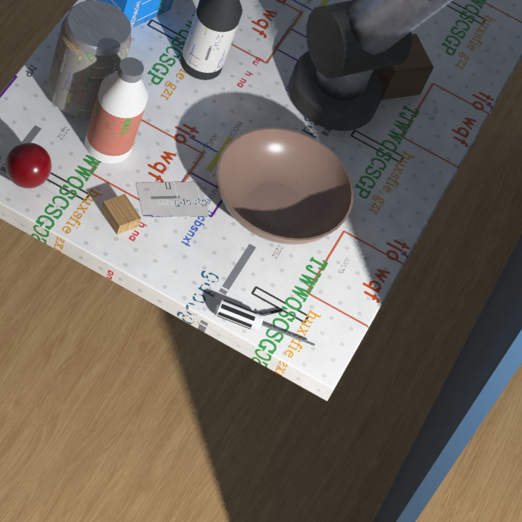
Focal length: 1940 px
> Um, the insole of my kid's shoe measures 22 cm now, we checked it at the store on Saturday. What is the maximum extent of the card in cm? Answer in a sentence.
The overall length of the card works out to 8 cm.
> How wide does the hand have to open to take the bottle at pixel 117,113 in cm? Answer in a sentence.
The bottle at pixel 117,113 measures 6 cm across.
